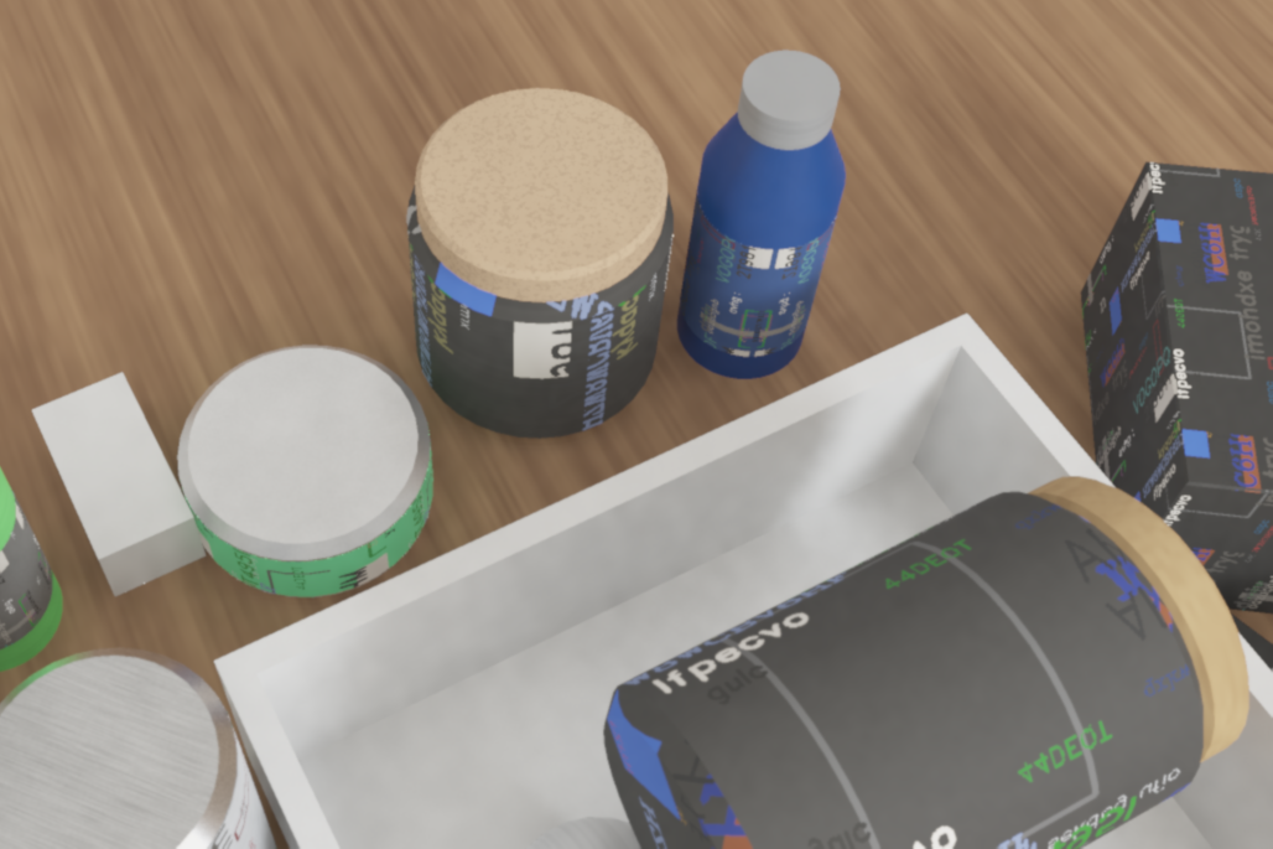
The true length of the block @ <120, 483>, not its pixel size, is 0.071 metres.
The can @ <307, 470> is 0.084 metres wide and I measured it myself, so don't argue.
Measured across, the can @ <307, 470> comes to 0.084 metres.
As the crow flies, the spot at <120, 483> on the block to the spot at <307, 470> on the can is 0.064 metres.
